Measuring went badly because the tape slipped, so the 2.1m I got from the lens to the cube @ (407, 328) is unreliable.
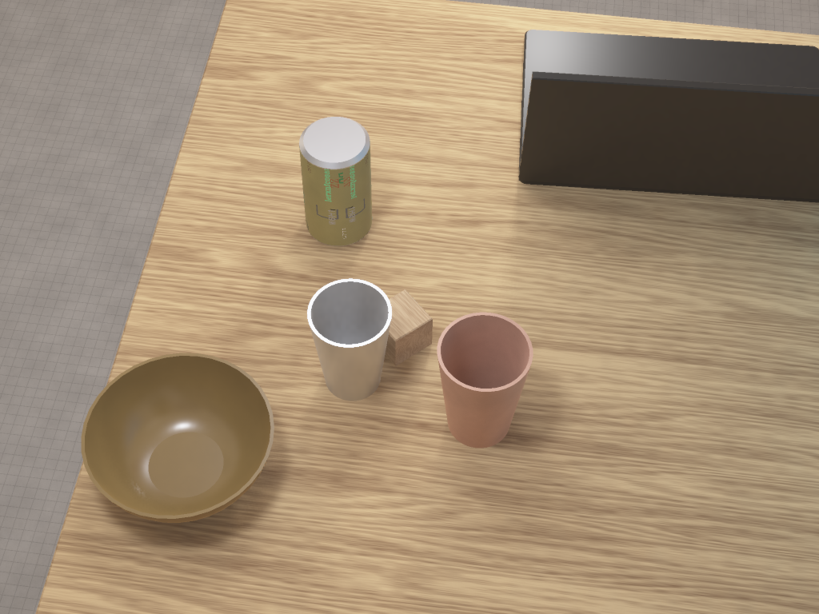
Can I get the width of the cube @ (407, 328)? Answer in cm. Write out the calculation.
Depth ≈ 125.3 cm
Endpoints: (389, 327), (432, 329)
Span in pixels = √((432 - 389)² + (329 - 327)²) = 43 px
Focal length ≈ 1370 px
Real span = depth × span in pixels / focal length = 125.3 × 43 / 1370 = 3.9 cm
